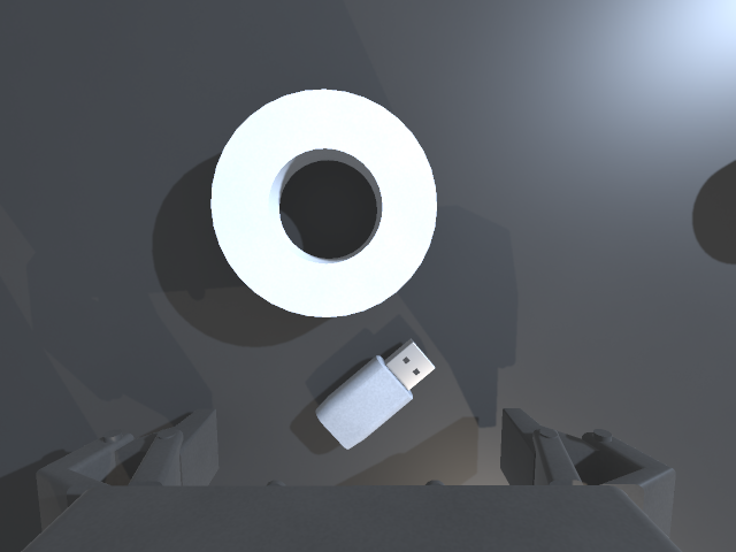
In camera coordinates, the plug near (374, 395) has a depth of 13.1 centimetres.
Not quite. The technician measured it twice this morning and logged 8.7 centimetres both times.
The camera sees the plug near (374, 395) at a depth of 8.7 centimetres.
